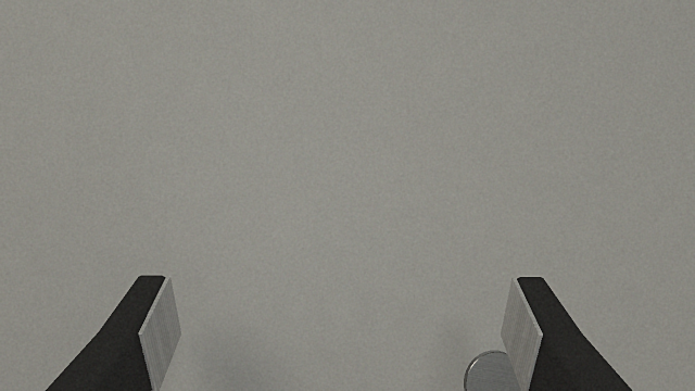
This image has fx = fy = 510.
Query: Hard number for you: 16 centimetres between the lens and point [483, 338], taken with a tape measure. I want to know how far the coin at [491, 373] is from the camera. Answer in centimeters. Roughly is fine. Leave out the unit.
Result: 16
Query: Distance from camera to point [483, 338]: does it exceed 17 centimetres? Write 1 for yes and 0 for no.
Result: 0
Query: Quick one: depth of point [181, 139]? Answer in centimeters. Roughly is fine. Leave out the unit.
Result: 14
